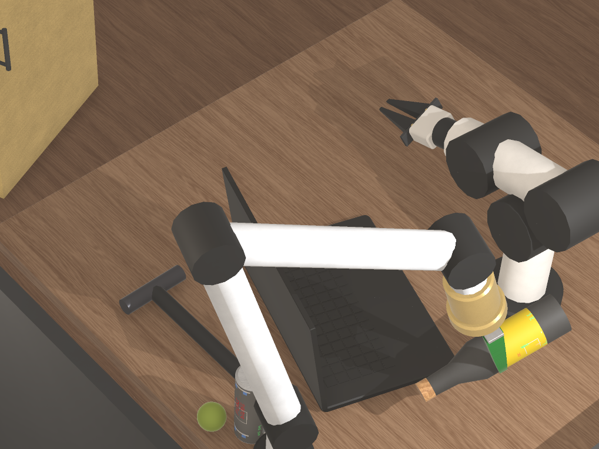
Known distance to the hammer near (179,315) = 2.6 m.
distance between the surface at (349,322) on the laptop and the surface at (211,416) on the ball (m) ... 0.28
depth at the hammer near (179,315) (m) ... 2.6
